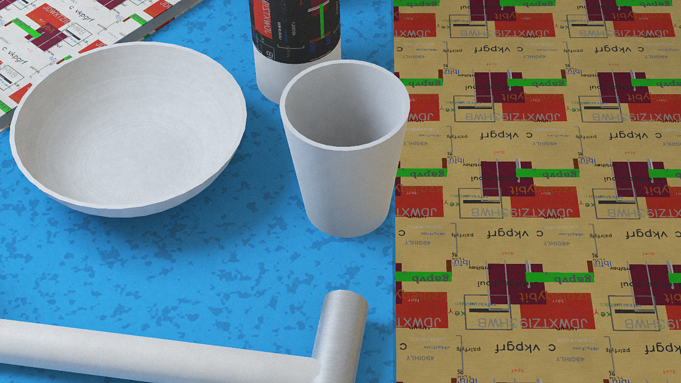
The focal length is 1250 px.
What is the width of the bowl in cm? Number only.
14.8

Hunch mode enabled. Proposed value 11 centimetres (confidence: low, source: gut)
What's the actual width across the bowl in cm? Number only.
14.8

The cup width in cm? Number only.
6.9

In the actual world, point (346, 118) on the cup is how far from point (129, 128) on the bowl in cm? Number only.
15.8

